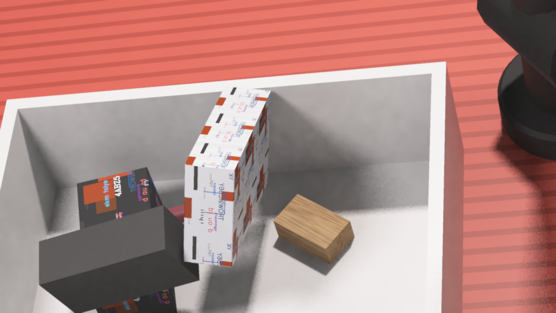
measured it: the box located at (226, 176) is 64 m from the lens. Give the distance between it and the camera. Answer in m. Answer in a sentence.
64 m can't be right. It looks like about 1.45 m.
